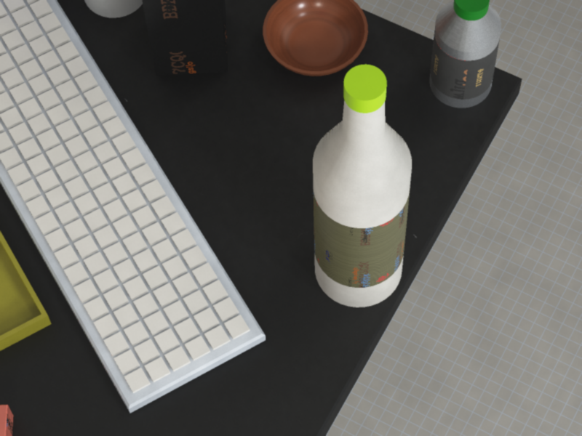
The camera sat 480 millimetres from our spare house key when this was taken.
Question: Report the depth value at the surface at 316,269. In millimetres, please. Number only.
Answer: 1353

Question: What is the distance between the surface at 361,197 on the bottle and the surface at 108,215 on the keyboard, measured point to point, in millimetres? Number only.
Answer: 291

